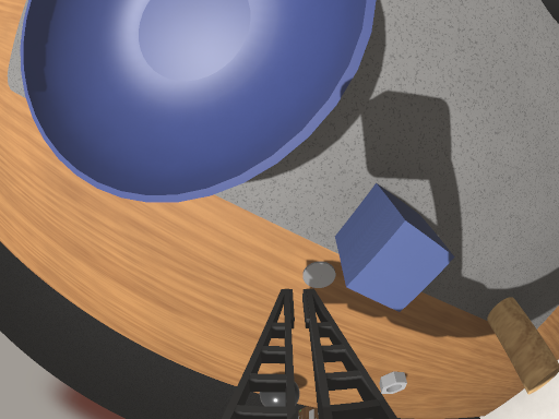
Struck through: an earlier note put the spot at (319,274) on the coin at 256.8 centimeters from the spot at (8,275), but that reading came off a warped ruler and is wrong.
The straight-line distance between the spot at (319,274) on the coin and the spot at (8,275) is 277.5 centimeters.
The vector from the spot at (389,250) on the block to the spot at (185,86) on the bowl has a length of 12.1 centimeters.
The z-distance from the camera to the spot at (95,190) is 14.9 centimeters.
